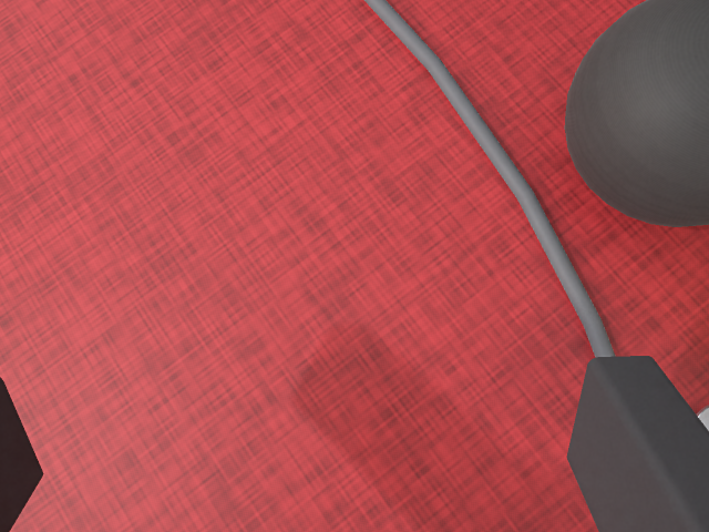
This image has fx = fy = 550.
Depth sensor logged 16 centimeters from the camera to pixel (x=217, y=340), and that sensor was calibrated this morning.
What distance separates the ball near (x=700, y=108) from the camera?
11 centimeters
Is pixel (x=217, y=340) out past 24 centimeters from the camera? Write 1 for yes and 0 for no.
0
